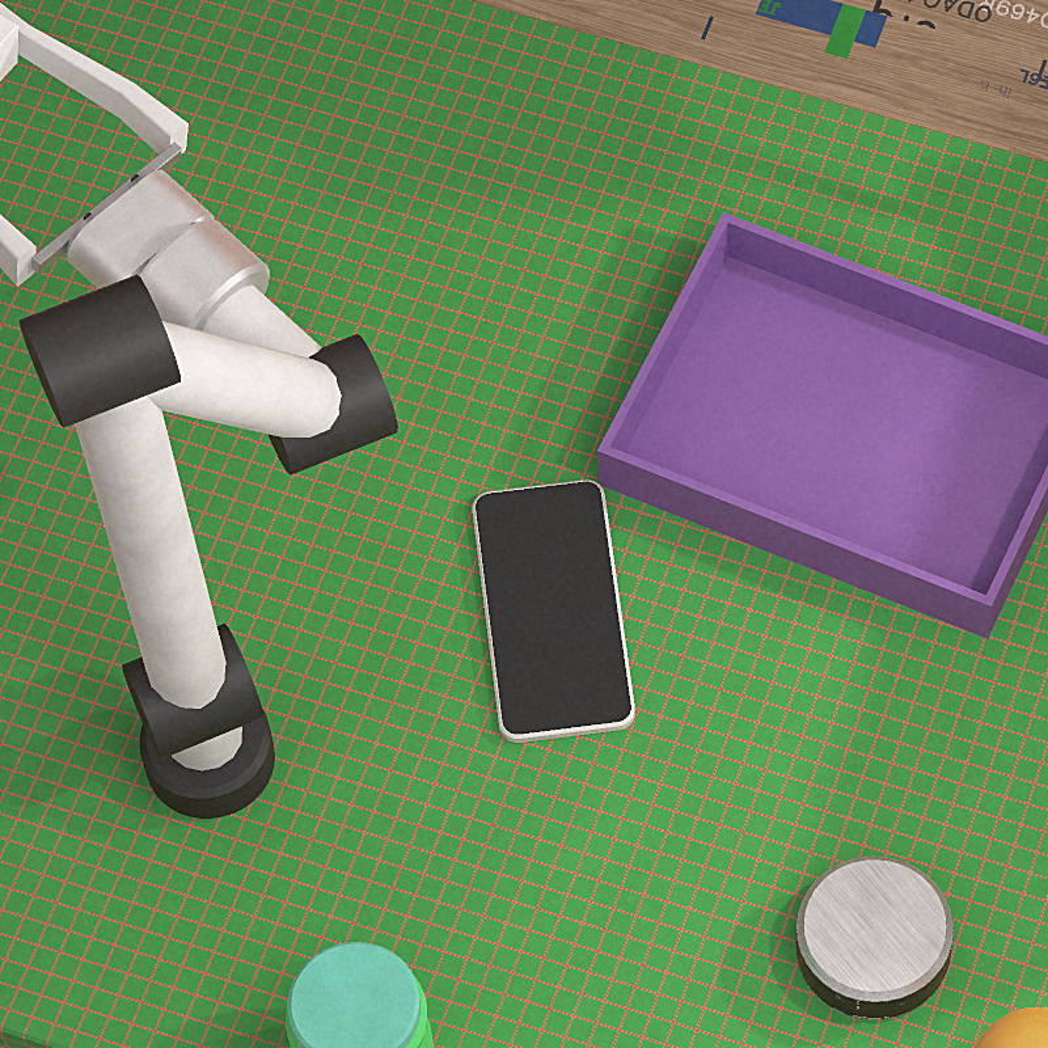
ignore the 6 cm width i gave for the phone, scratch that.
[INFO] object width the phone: 8 cm
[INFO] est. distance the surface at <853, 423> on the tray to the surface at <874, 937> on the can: 34 cm
